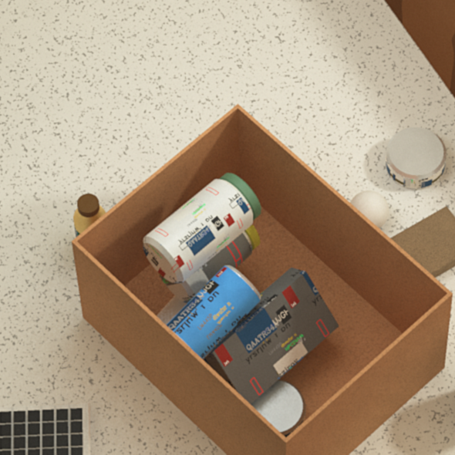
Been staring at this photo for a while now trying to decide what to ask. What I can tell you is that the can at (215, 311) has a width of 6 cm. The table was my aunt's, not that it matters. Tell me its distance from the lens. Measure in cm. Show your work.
True size ~ 6.0 cm (given)
Edges: (197, 293), (233, 328)
Size in pixels = sqrt((233 - 197)**2 + (328 - 293)**2) = 50 px
Focal length ~ 2700 px
Depth = focal length * true size / size in pixels = 2700 * 6.0 / 50 = 324.0 cm
